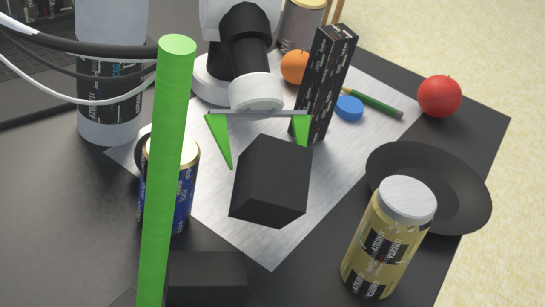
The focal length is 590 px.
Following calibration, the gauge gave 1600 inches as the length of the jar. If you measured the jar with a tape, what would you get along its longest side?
Roughly 6.3 inches. The 1600 inches figure must have the wrong number or unit.
